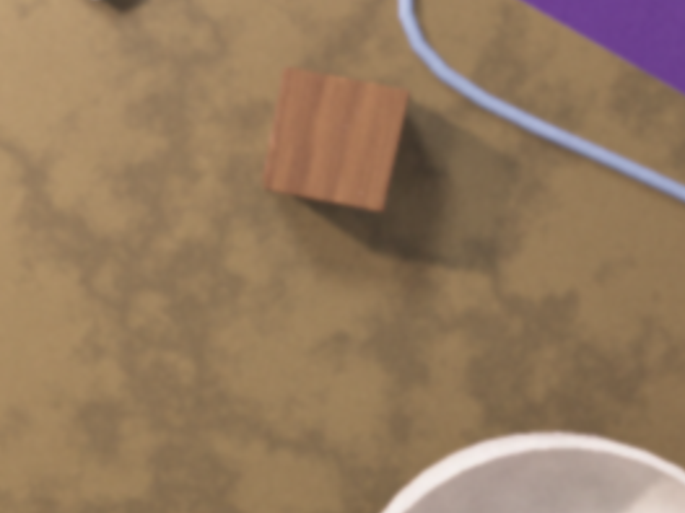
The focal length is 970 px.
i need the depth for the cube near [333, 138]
~338 mm
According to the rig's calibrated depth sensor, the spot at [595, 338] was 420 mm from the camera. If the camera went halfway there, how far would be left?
210 mm
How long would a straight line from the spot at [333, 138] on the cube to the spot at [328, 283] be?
~77 mm
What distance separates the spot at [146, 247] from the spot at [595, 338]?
~191 mm
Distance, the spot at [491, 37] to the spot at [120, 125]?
~151 mm
